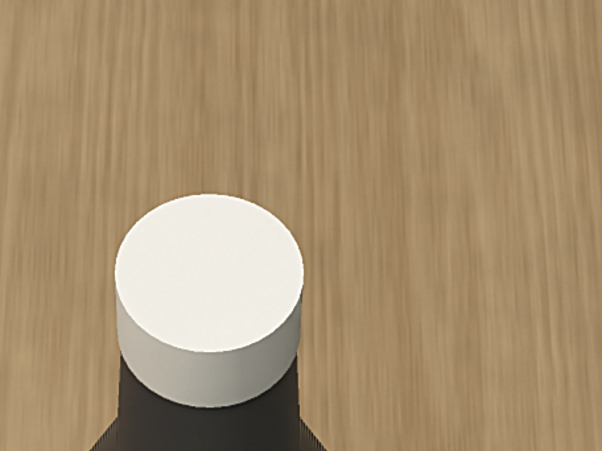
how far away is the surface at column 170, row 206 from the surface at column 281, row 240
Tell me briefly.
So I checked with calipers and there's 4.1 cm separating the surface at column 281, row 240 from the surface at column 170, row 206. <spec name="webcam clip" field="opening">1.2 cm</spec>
I get 4.1 cm.

